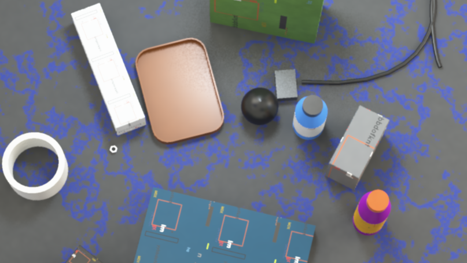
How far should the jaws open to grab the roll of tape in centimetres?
Maybe 9 centimetres.
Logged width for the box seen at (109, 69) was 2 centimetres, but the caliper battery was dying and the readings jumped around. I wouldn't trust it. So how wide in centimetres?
5 centimetres
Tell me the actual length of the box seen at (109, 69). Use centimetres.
close to 20 centimetres
